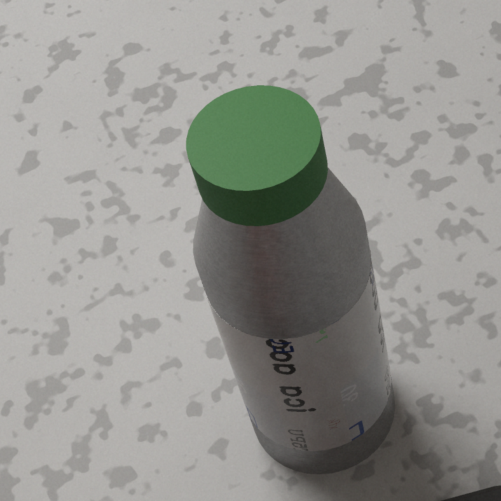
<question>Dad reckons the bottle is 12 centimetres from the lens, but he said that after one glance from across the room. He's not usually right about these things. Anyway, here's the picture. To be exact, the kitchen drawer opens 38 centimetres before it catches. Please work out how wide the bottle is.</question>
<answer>4.1 centimetres</answer>
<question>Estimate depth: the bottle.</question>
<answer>31.5 centimetres</answer>
